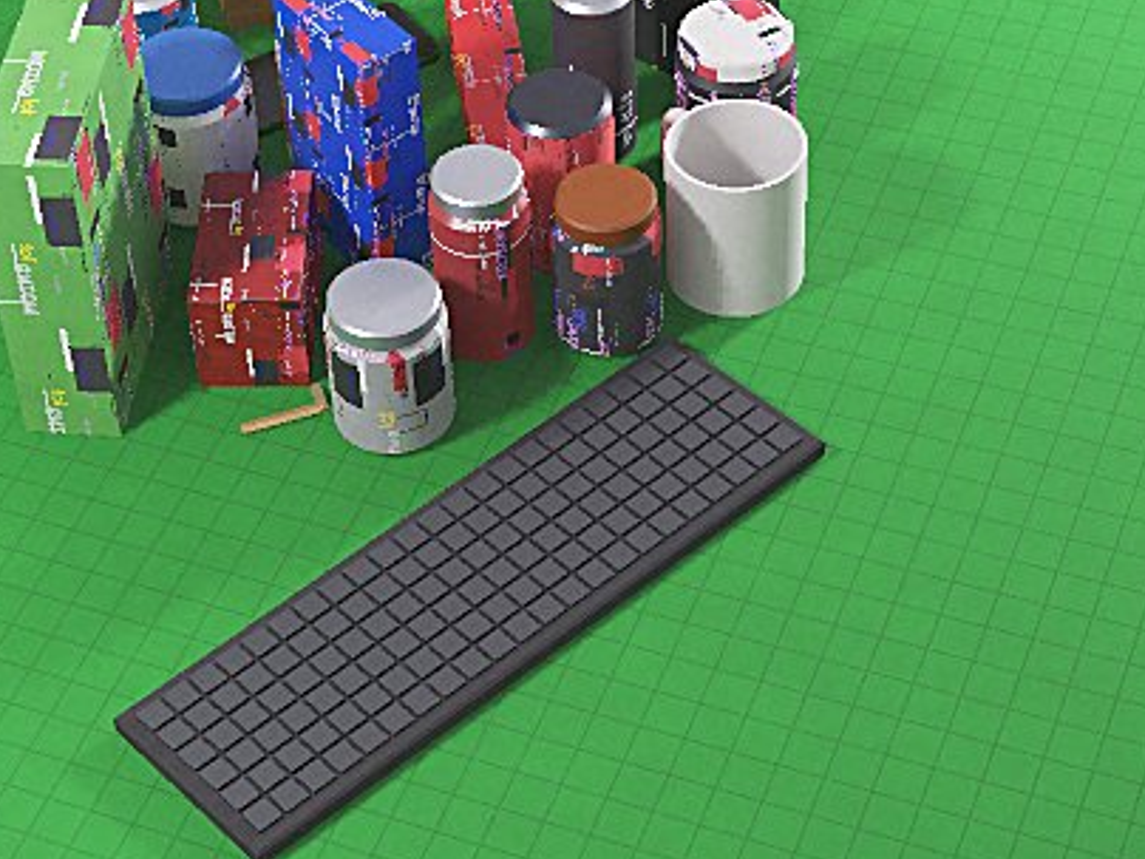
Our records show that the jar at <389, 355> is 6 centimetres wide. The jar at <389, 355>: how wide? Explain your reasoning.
True size = 6.0 cm (as stated)
There's nothing to calculate: the width is 6.0 cm.
